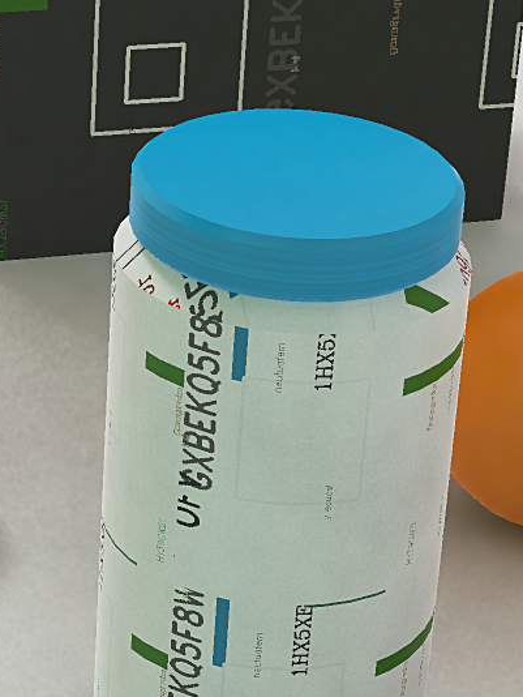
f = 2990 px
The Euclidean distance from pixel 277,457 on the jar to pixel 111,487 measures 52 mm.
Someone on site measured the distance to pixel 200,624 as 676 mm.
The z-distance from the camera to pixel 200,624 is 676 mm.
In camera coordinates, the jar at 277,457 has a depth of 652 mm.
